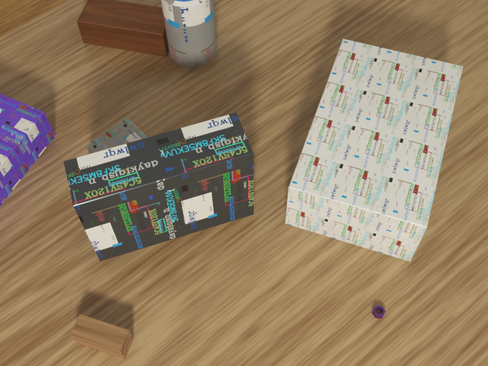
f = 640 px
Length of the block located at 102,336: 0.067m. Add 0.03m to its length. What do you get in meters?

0.097m.

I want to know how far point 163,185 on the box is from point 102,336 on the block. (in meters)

Approximately 0.183m.

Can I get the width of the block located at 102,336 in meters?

Approximately 0.031m.

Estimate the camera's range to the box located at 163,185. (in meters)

Approximately 0.7m.

